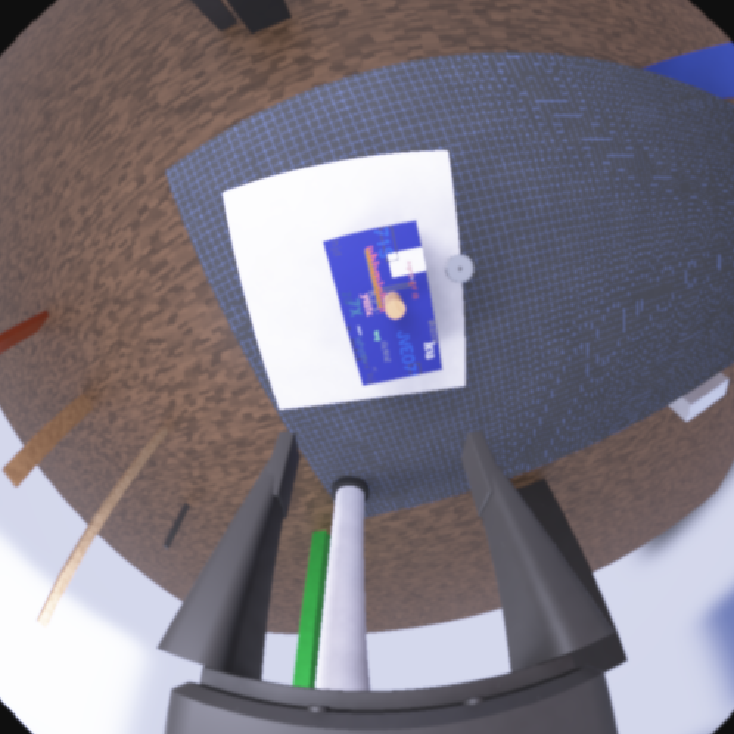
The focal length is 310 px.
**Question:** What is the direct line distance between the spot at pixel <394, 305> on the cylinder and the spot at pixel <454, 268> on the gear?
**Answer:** About 17.7 centimetres.

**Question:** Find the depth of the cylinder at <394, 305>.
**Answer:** About 35.7 centimetres.

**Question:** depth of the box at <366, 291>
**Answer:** About 39.7 centimetres.

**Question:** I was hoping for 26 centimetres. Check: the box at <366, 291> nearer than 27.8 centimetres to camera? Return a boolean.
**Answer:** False

